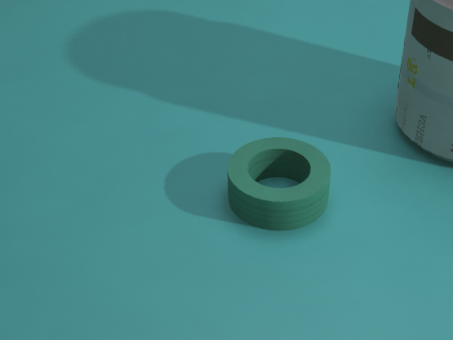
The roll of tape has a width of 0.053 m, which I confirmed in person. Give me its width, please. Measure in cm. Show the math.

True size ≈ 5.3 cm (from the question)
There's nothing to calculate: the width is 5.3 cm.
